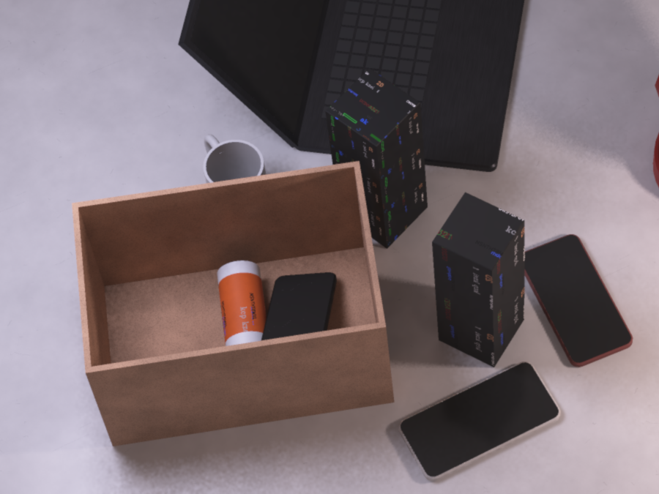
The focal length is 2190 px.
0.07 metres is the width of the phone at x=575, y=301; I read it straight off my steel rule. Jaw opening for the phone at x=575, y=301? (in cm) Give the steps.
Actual size = 7.0 cm, as given
Answer: 7.0 cm
